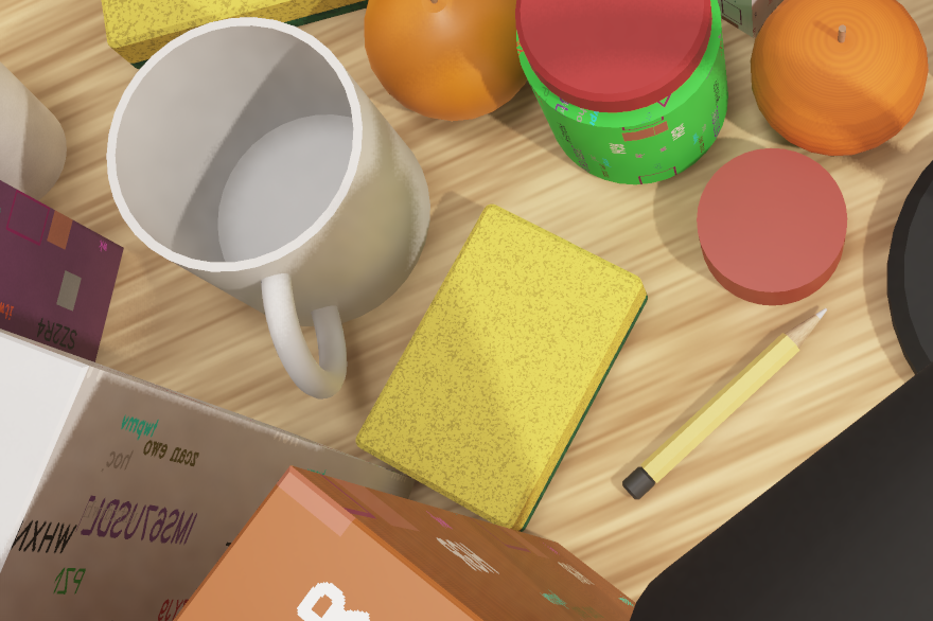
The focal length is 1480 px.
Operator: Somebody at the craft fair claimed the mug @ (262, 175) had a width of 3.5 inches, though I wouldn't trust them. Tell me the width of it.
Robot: 3.1 inches.
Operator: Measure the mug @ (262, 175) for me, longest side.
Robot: 5 inches.
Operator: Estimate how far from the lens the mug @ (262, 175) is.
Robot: 22.8 inches.
